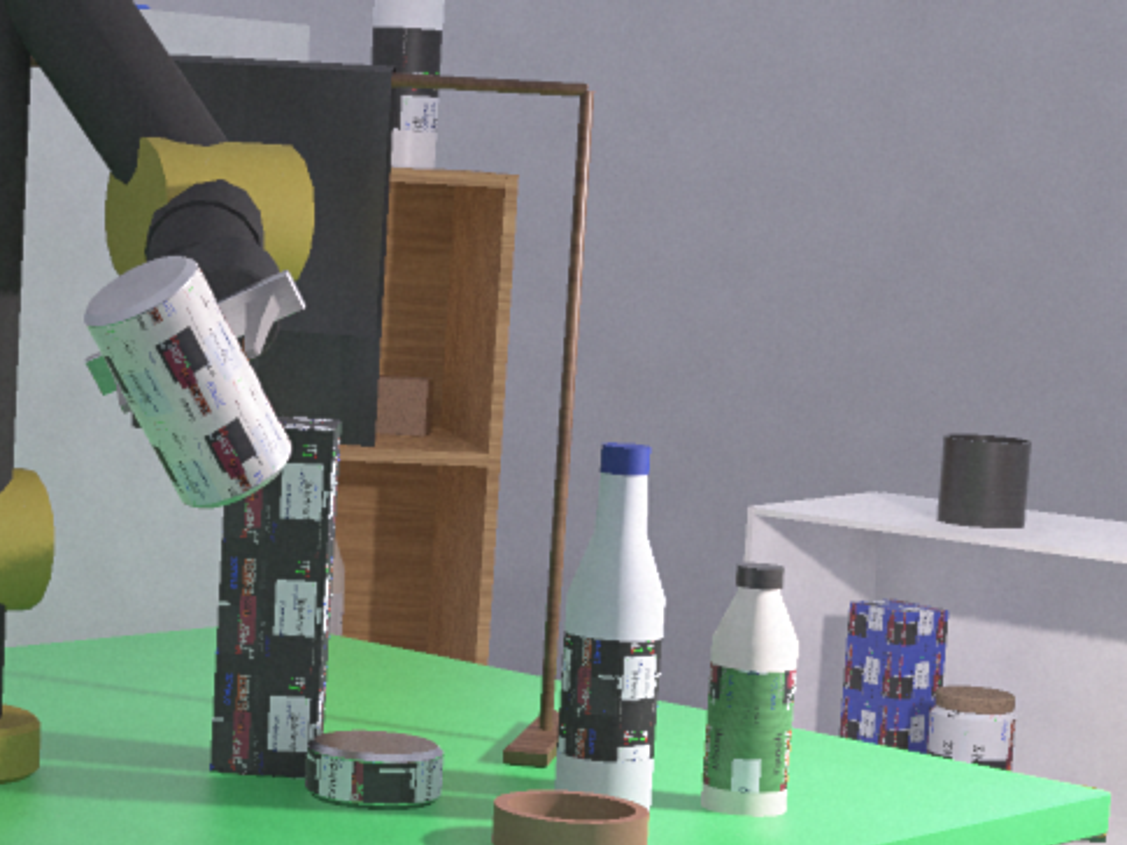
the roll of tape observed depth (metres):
1.83
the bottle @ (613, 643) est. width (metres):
0.06
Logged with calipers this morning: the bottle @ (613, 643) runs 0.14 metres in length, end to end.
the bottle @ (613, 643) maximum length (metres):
0.14
